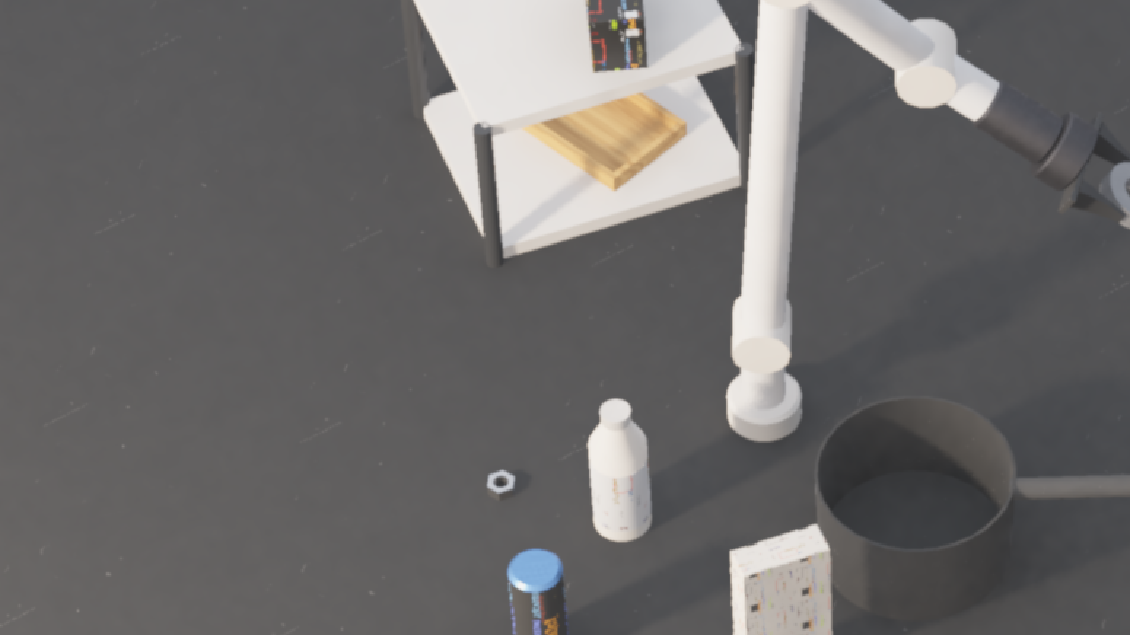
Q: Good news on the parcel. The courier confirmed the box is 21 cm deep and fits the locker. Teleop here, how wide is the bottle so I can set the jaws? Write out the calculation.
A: Depth: about 489.4 cm
Endpoints: (591, 472), (648, 468)
Apparent span = sqrt((648 - 591)^2 + (472 - 468)^2) = 57 px
Focal length: about 4920 px
True span = depth * apparent span / focal length = 489.4 * 57 / 4920 = 5.7 cm
